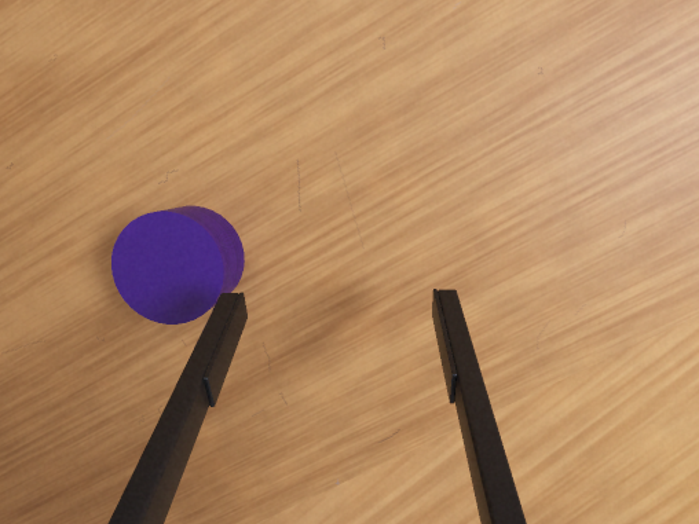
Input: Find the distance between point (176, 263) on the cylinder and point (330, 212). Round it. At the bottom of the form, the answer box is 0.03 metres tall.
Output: 0.06 metres.
